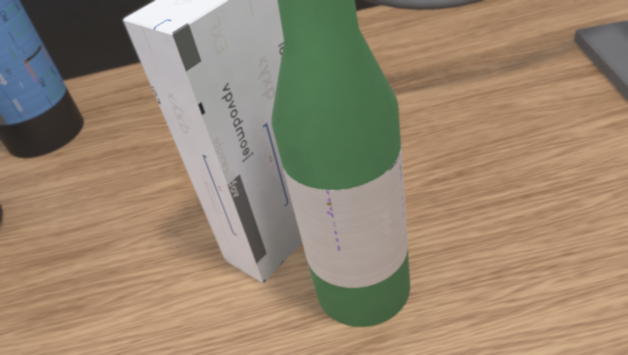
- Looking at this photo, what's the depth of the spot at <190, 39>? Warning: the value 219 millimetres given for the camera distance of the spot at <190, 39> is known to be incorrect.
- 247 millimetres
